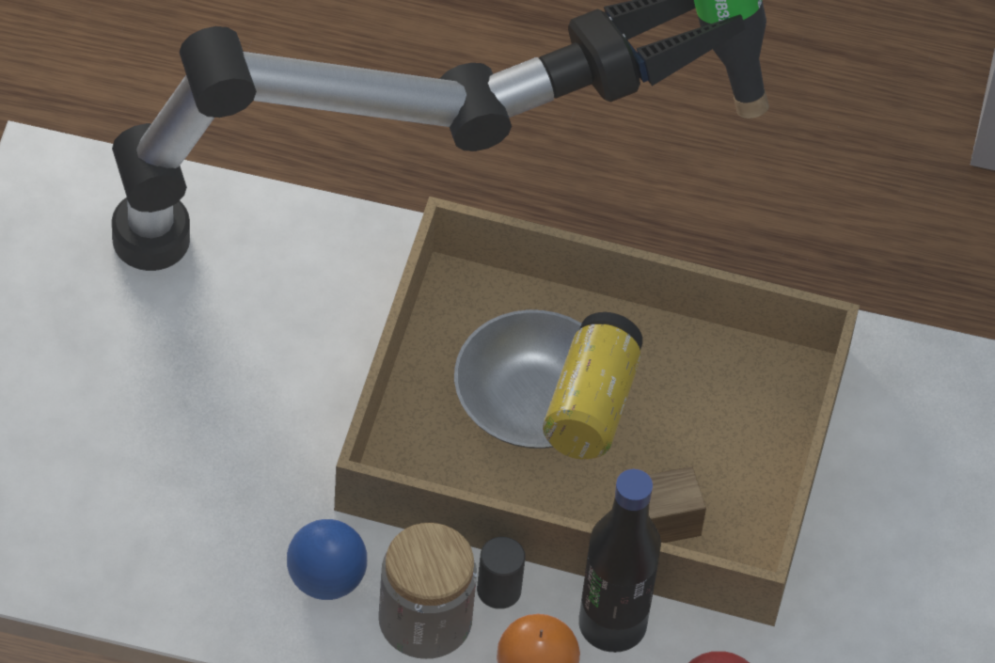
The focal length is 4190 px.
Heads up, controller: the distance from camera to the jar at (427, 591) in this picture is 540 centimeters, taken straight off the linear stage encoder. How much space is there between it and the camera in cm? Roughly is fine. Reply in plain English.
That's given as 540 centimeters.
